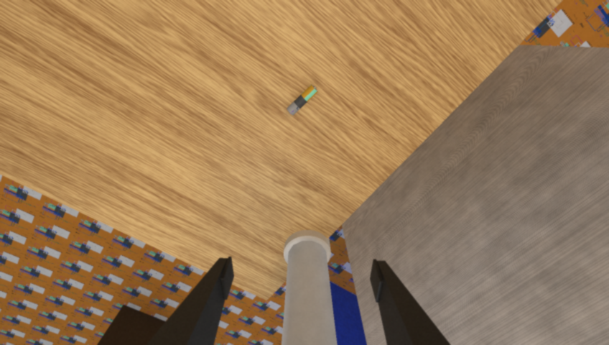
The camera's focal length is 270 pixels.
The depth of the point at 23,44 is 36.2 cm.
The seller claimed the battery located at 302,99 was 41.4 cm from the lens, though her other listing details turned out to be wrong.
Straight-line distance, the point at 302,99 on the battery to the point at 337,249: 144.8 cm.
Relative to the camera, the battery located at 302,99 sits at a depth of 38.3 cm.
